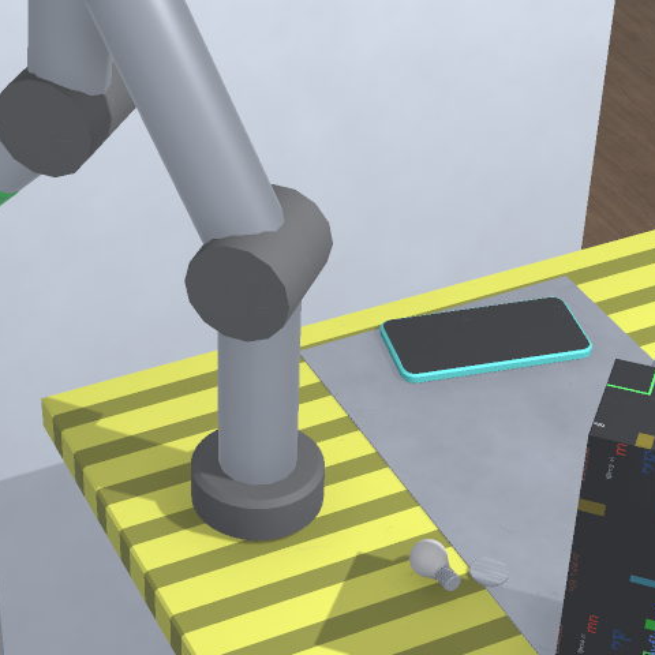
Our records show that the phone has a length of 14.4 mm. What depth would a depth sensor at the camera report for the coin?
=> Approx. 116.6 cm.
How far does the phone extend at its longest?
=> 14.4 mm can't be right. It looks like about 14.4 cm.
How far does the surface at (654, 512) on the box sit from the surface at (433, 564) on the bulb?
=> Approx. 19.4 cm.
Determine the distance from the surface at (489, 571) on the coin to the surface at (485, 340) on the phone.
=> Approx. 23.2 cm.
